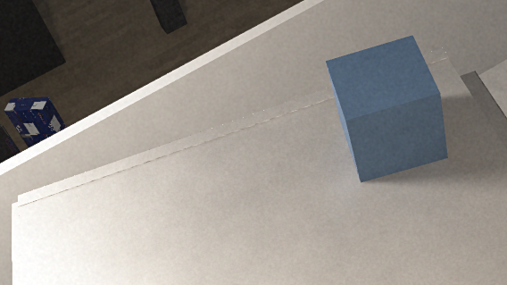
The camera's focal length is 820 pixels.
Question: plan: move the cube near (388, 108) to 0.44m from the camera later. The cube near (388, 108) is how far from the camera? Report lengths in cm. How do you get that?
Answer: True span: about 4.2 cm
Edge pixels: (341, 121), (439, 93)
Apparent span = sqrt((439 - 341)^2 + (121 - 93)^2) = 102 px
Distance = focal length * true span / apparent span = 820 * 4.2 / 102 = 33.8 cm
